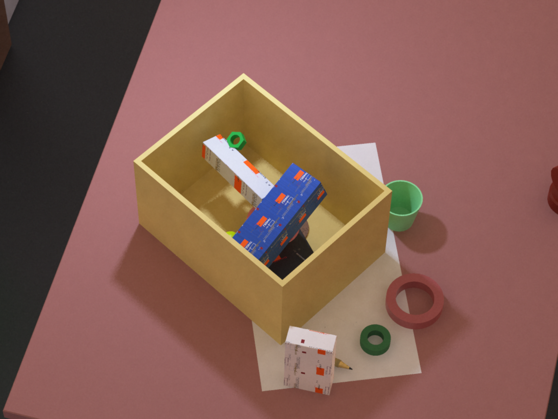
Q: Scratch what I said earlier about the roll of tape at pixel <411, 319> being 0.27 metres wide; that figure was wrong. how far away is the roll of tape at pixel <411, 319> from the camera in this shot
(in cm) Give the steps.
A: Real span ≈ 11.2 cm
Opposite edges: (386, 297), (443, 304)
Apparent span = sqrt((443 - 386)^2 + (304 - 297)^2) = 57 px
Focal length ≈ 1830 px
Distance from the camera = focal length * real span / apparent span = 1830 * 11.2 / 57 = 359.6 cm
